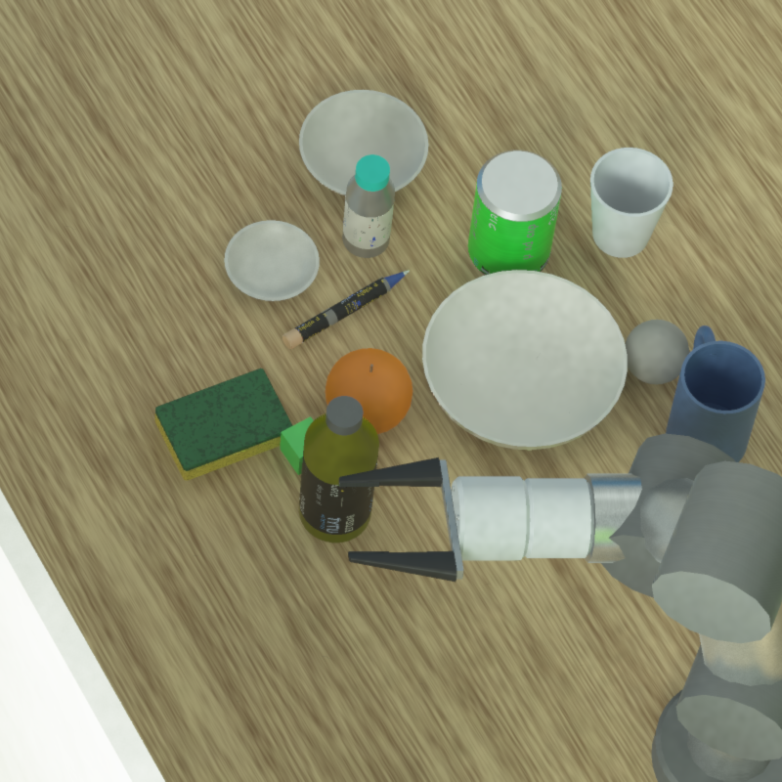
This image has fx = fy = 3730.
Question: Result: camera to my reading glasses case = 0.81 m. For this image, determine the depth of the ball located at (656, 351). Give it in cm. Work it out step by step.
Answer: Actual size ~ 5.3 cm
Opposite edges: (627, 351), (688, 351)
Size in the image = 688 - 627 = 61 px
Depth = focal length * actual size / size in the image = 3730 * 5.3 / 61 = 324.1 cm
